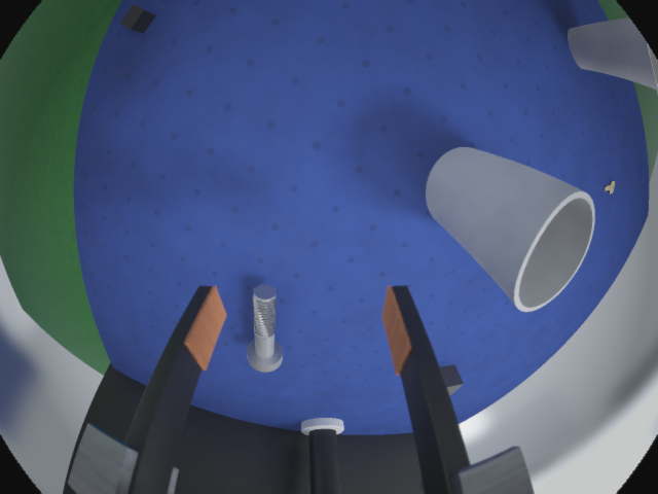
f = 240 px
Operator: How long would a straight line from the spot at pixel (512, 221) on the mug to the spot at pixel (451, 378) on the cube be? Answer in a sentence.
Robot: The 3D distance between the spot at pixel (512, 221) on the mug and the spot at pixel (451, 378) on the cube comes to 31.6 cm.
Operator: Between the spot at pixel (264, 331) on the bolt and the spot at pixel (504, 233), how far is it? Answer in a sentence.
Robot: The 3D distance between the spot at pixel (264, 331) on the bolt and the spot at pixel (504, 233) comes to 19.1 cm.
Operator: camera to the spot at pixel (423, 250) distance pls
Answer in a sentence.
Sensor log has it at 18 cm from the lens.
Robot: The depth of the spot at pixel (423, 250) is 18 cm.
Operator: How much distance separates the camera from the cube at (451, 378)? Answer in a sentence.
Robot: Measured from the camera, the cube at (451, 378) is 26.8 cm away.
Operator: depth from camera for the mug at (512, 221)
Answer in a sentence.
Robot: The mug at (512, 221) sits 7.6 cm from the camera.
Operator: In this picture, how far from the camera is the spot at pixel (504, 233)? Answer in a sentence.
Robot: The distance from the camera to the spot at pixel (504, 233) is 8 cm.
